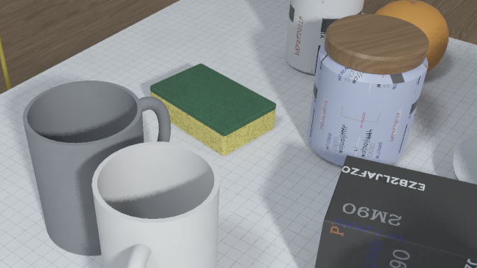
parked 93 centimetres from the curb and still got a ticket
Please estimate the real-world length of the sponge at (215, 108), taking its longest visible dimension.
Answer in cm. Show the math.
Depth ≈ 57.7 cm
Opposite edges: (160, 81), (260, 135)
Span in the image = sqrt((260 - 160)^2 + (135 - 81)^2) = 114 px
Focal length ≈ 610 px
Physical span = depth * span in the image / focal length = 57.7 * 114 / 610 = 10.8 cm
